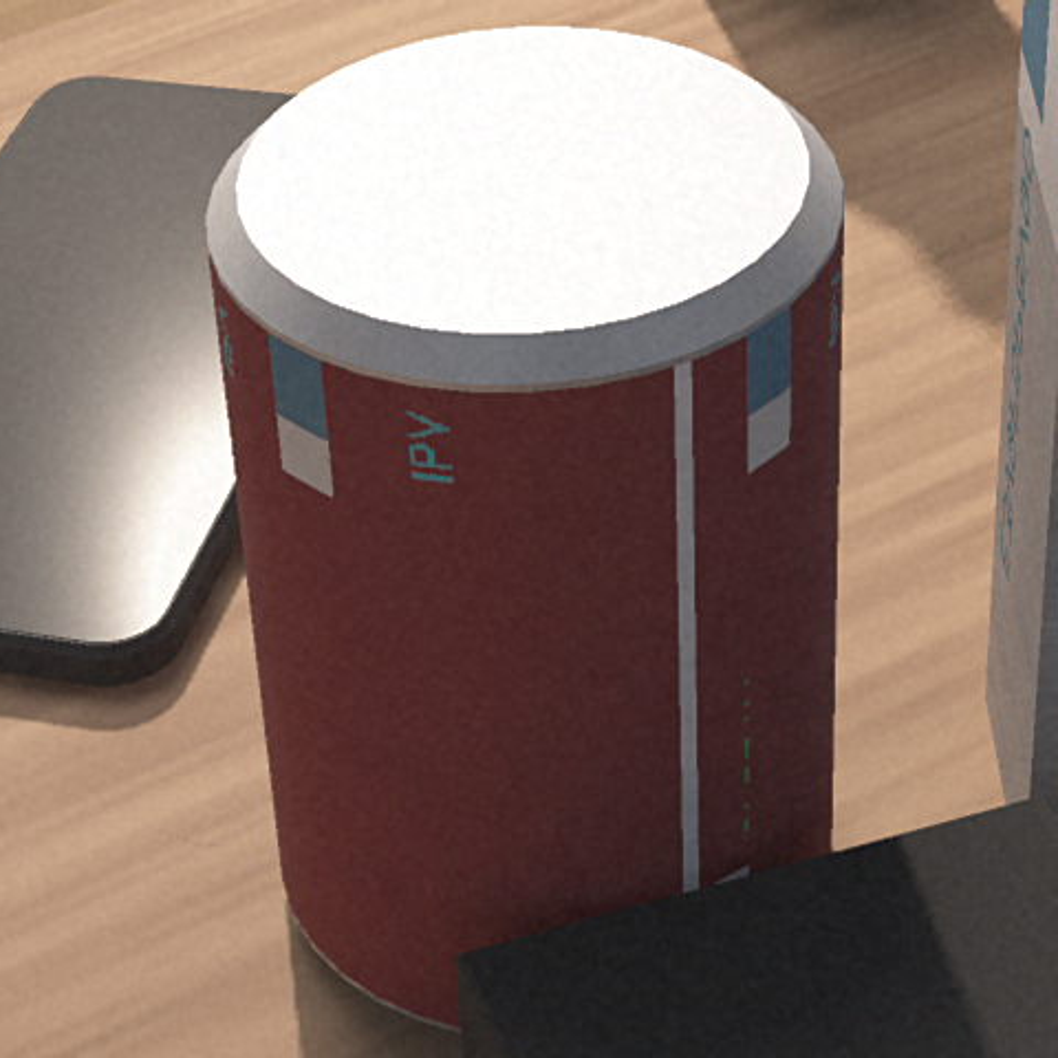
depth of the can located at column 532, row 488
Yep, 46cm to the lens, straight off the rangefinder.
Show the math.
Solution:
Depth ≈ 46.0 cm (your figure)
Answer: 46.0 cm
